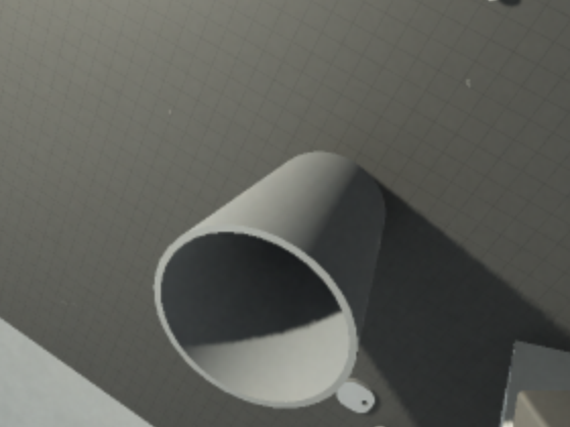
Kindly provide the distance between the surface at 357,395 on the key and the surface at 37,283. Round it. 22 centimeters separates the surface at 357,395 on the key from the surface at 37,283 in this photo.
22 centimeters
